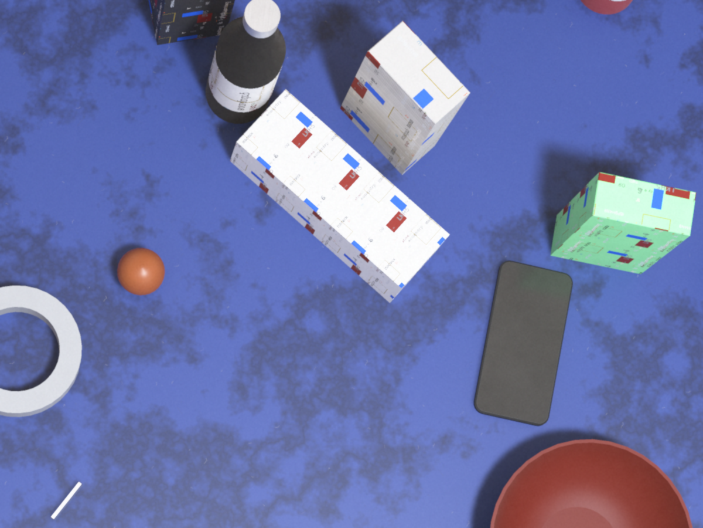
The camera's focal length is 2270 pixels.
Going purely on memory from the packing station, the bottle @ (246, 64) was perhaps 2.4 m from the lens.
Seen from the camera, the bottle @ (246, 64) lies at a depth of 1.96 m.
